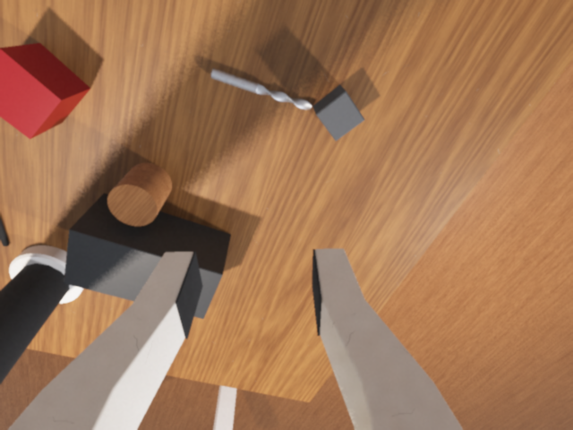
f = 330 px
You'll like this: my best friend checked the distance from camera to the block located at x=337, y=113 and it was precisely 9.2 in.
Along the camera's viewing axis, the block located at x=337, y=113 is 9.2 in out.
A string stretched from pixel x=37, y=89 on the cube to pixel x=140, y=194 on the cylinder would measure 3.5 in.
